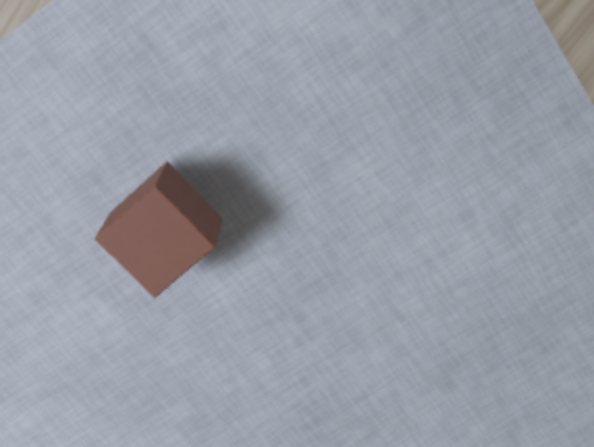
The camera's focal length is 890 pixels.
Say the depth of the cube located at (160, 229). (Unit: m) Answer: Its depth is about 0.306 m.
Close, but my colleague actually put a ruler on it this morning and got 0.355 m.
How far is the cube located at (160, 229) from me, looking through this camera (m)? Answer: 0.355 m, as you mentioned.
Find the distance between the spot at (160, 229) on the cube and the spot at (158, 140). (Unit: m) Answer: Straight line: 0.045 m.
